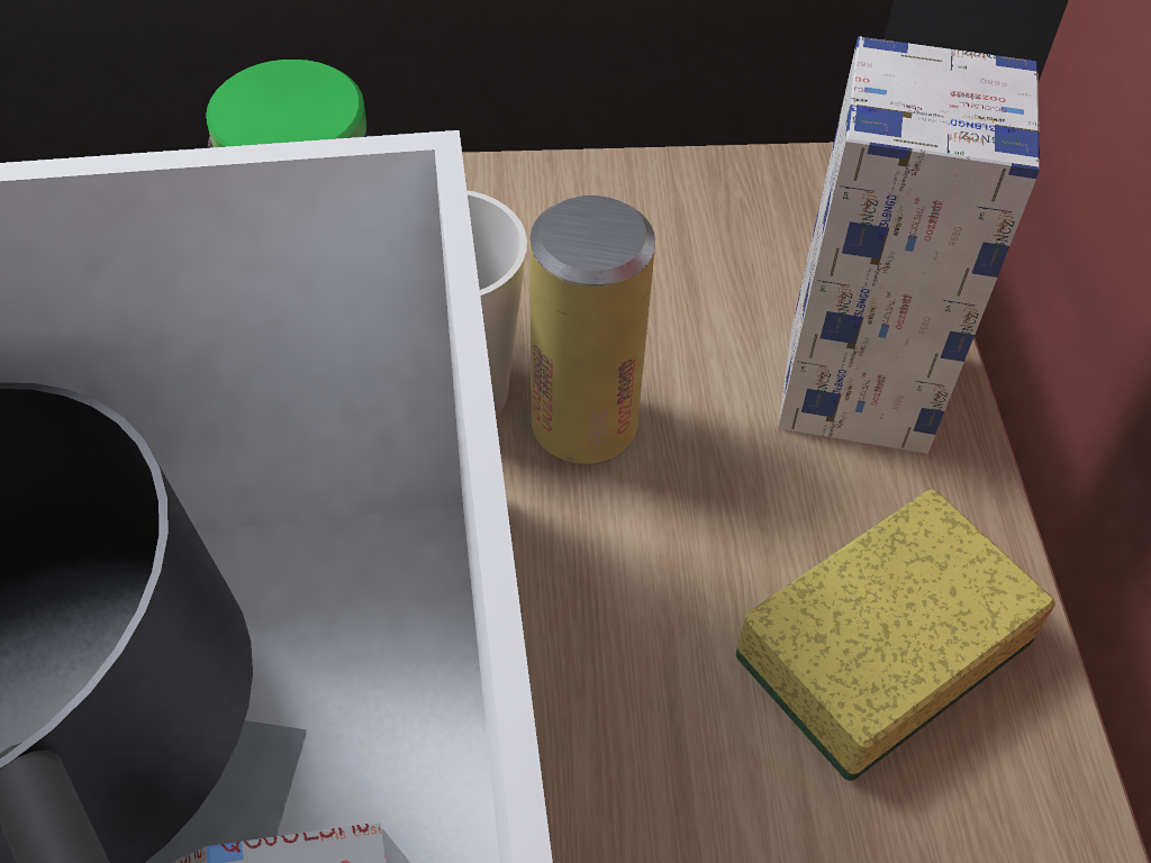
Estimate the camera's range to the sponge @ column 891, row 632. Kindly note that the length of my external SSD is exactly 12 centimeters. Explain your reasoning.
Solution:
Physical size ≈ 11.9 cm
Opposite edges: (783, 709), (996, 545)
Apparent size = √((996 − 783)² + (709 − 545)²) = 269 px
Focal length ≈ 1320 px
Depth = focal length × physical size / apparent size = 1320 × 11.9 / 269 = 58.4 cm
